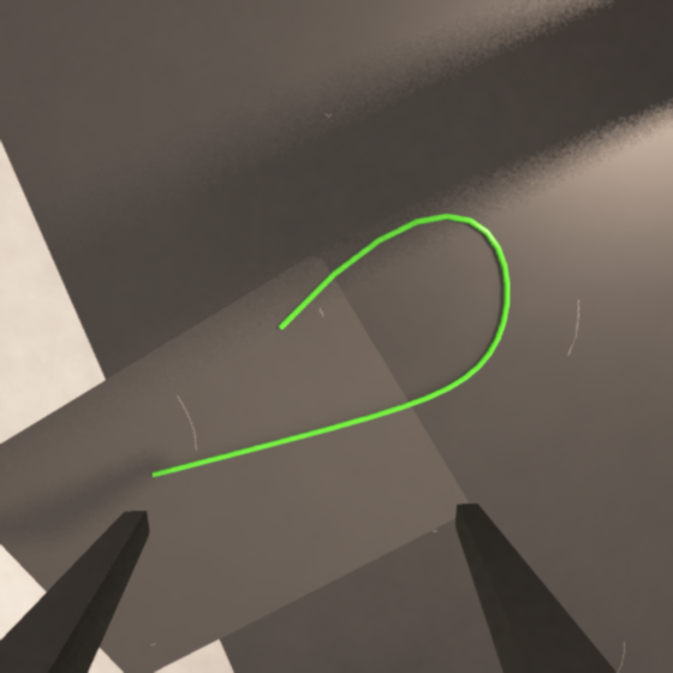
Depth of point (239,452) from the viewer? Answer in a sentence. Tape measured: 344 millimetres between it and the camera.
Point (239,452) has a depth from the camera of 344 millimetres.
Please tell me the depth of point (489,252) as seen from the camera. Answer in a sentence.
Point (489,252) has a depth from the camera of 313 millimetres.
